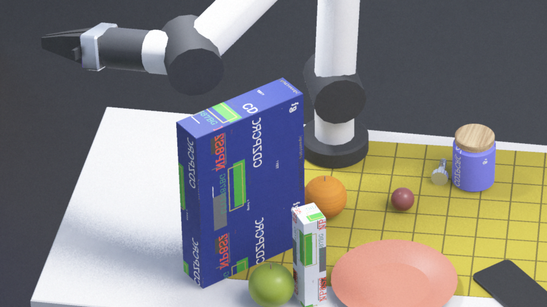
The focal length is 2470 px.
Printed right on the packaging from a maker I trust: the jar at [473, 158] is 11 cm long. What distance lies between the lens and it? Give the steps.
True span = 11.0 cm (given)
Opposite edges: (472, 191), (475, 124)
Span in the image = √((475 - 472)² + (191 - 124)²) = 67 px
Distance from the camera = focal length × true span / span in the image = 2470 × 11.0 / 67 = 405.5 cm
